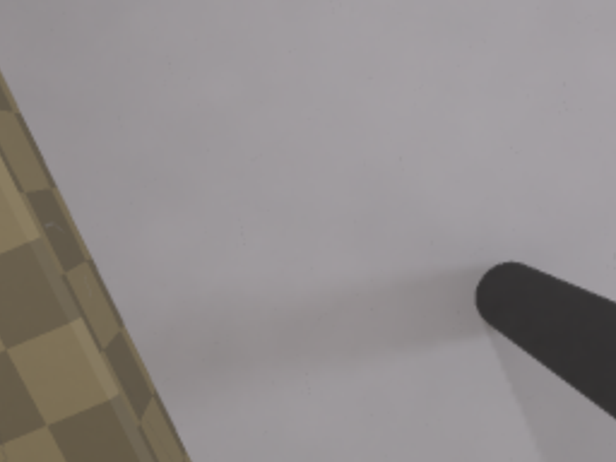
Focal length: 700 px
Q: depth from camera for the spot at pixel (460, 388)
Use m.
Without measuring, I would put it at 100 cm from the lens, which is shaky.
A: 0.907m
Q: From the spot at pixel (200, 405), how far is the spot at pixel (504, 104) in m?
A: 0.537m
